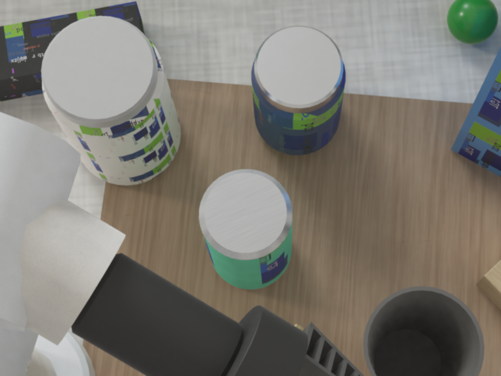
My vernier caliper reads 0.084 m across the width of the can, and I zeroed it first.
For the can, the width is 0.084 m.
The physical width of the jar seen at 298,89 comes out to 0.091 m.
